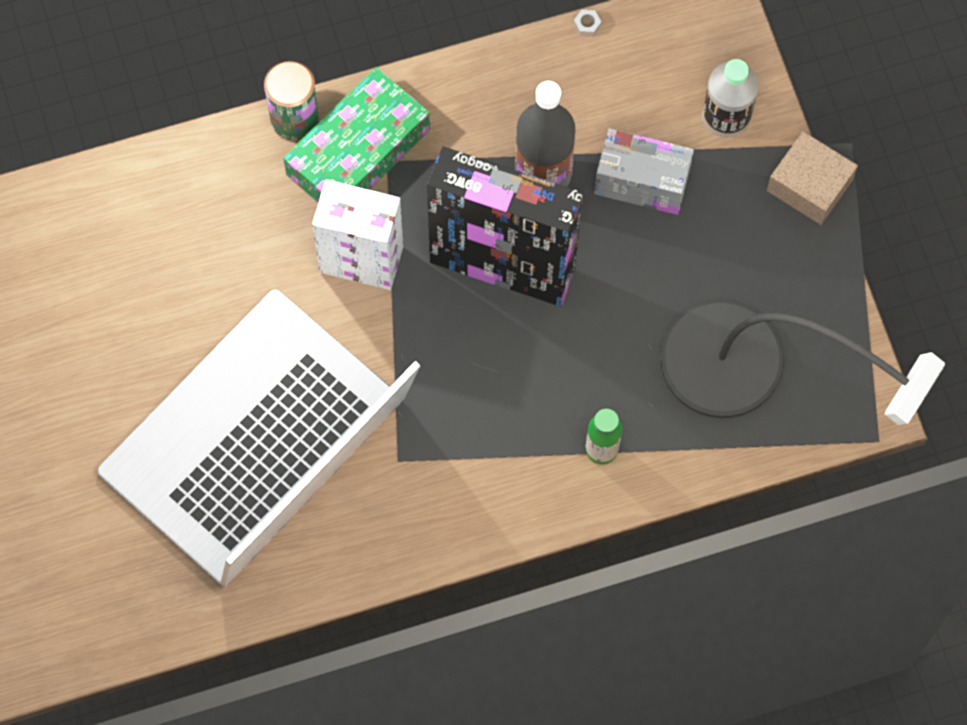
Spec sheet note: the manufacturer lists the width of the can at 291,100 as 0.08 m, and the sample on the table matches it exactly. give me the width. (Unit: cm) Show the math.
Actual size ≈ 8.0 cm (your figure)
Answer: 8.0 cm
